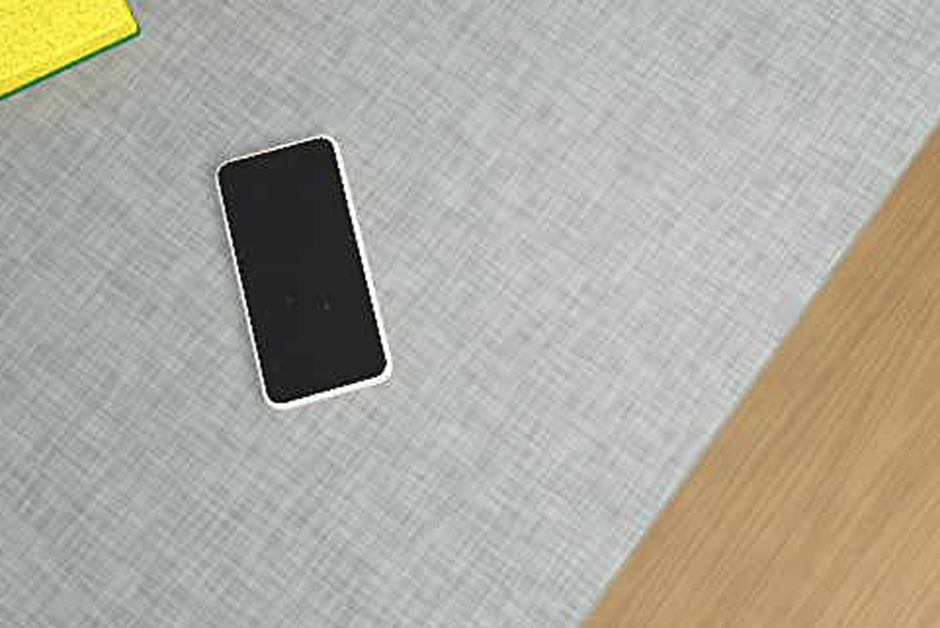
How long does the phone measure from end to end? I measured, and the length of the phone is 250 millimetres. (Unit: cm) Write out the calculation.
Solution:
True size = 25.0 cm (given)
No estimate is needed, so the answer is 25.0 cm.
